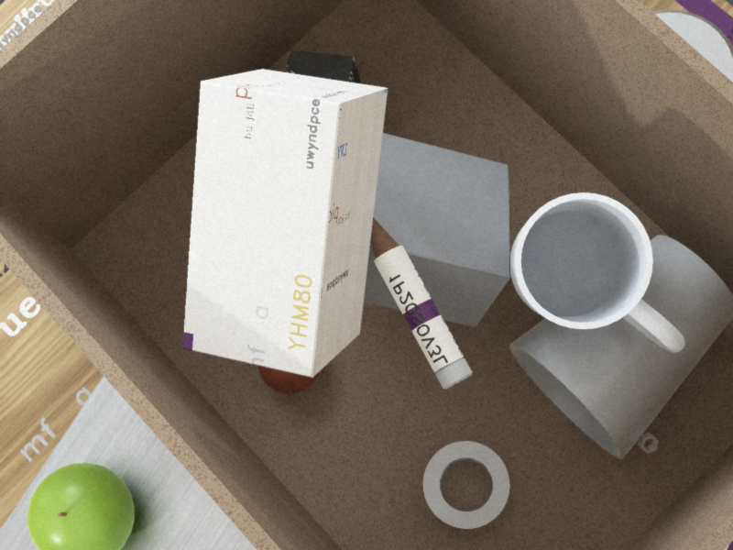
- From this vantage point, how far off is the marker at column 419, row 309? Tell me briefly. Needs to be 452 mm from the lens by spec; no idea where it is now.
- Close to 591 mm.
